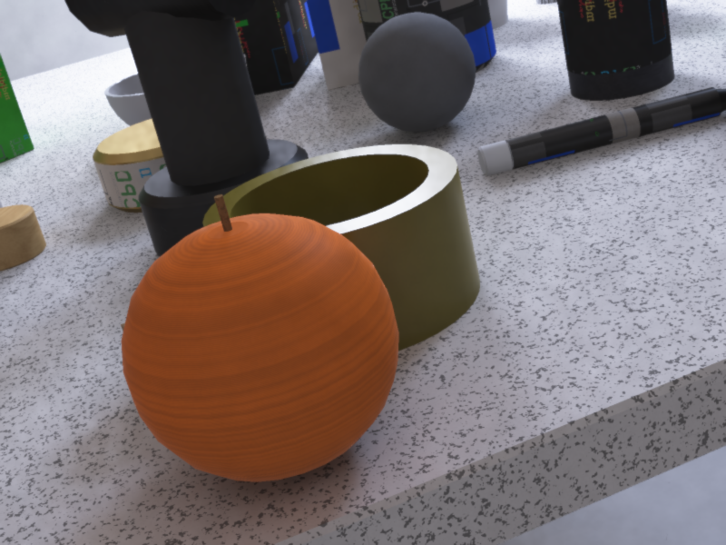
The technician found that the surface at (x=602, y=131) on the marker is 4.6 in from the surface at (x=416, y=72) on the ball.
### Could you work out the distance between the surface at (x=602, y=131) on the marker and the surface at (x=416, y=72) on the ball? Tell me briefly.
According to the information above, 4.6 in.

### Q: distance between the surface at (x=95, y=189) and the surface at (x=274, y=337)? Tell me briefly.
I get 17 in.

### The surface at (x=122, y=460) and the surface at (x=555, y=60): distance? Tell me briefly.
Straight line: 18.6 in.

